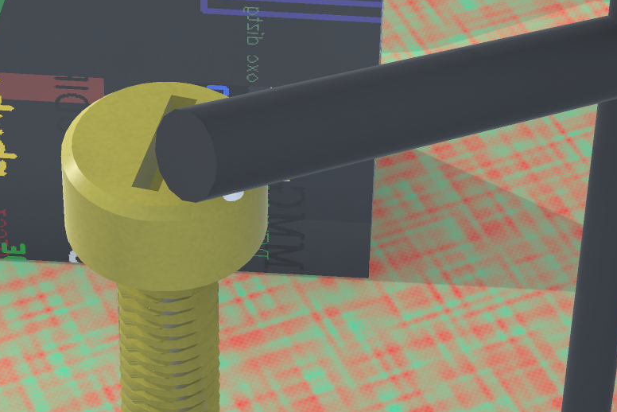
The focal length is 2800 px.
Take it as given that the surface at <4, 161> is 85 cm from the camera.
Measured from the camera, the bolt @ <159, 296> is 50.9 cm away.
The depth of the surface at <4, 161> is 85 cm.
